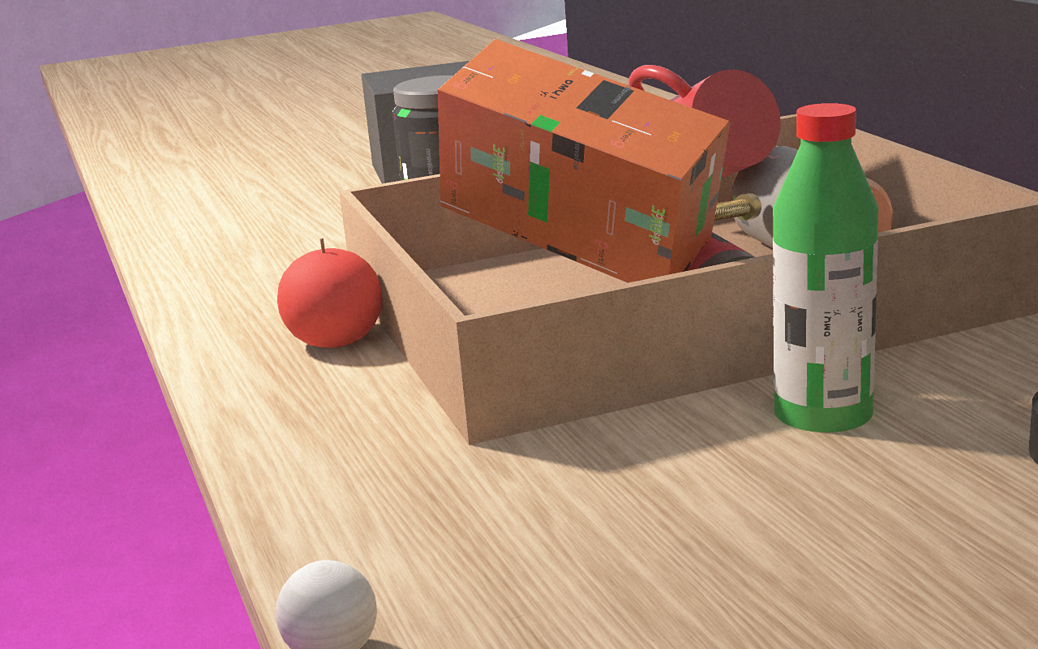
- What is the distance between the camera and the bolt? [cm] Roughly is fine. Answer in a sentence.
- I'd say 92 cm.
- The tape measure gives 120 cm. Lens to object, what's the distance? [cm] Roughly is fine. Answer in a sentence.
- That's given as 120 cm.
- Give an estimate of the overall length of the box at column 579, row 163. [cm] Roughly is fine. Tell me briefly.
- 24 cm end to end.
